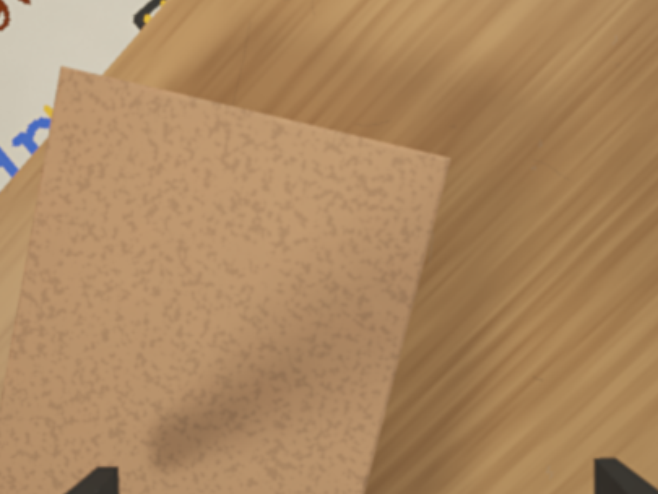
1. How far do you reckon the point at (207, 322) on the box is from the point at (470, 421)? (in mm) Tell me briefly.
Around 99 mm.
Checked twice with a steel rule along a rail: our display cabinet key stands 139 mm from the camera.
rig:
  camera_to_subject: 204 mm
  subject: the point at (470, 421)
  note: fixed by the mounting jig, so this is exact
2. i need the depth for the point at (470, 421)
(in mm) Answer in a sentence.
No need to estimate: it's 204 mm.
